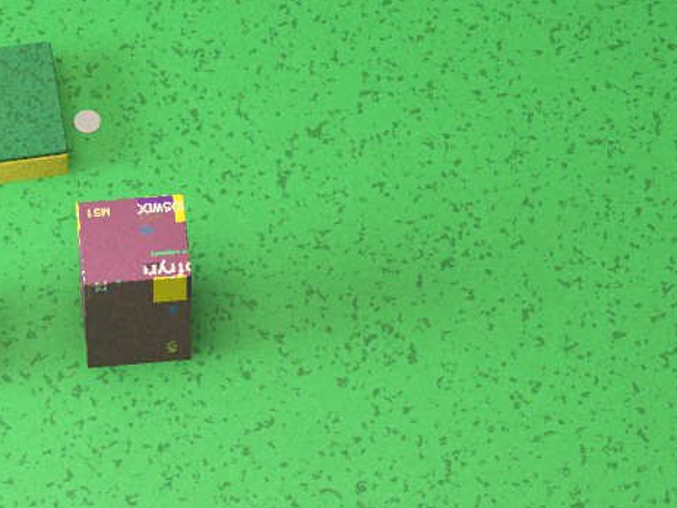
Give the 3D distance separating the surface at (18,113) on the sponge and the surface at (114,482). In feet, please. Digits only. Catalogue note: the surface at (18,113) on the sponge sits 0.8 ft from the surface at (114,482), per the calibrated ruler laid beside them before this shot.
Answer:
0.8
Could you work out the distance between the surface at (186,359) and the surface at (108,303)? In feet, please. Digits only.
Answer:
0.3
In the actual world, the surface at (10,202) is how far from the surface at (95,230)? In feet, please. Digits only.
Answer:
0.5
